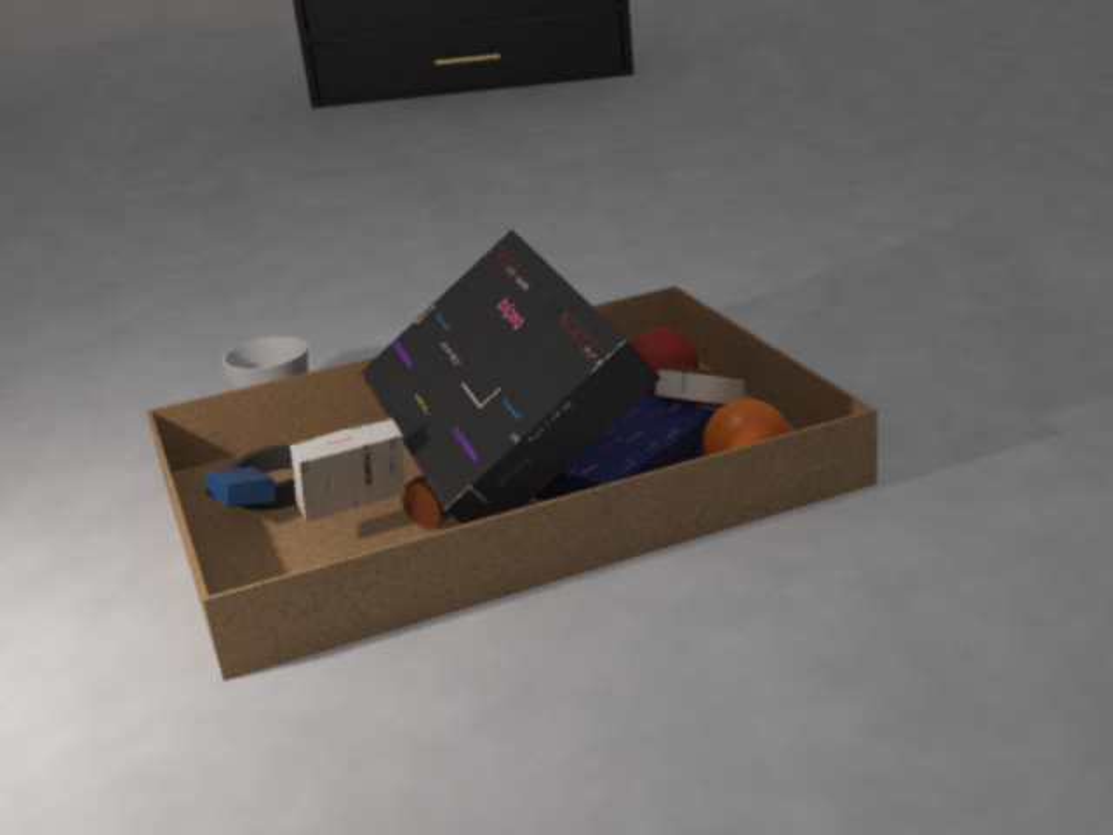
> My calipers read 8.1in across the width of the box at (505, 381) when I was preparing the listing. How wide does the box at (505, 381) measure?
8.1in wide.
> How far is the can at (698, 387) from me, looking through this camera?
49.3in.
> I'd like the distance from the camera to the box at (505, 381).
The depth is 45.2in.
